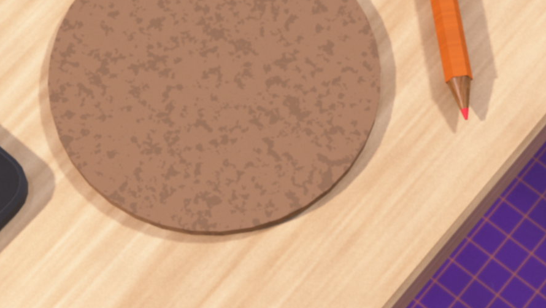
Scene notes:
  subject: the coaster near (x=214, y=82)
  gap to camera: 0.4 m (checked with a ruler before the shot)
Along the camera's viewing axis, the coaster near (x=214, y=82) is 0.4 m out.
